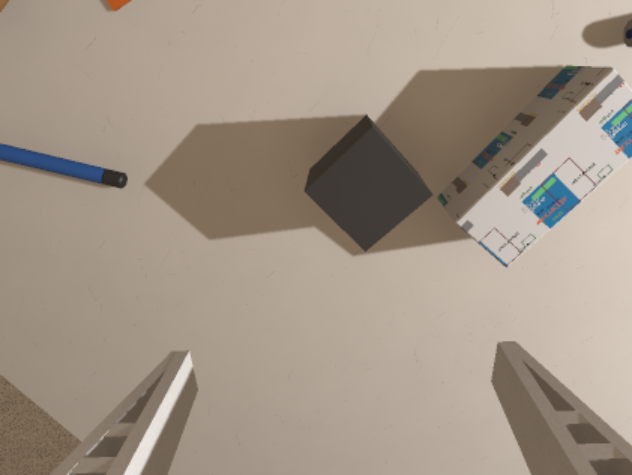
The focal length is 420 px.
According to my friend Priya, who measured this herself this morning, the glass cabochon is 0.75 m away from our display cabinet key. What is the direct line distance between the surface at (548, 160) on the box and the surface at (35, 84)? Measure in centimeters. 29.5 cm
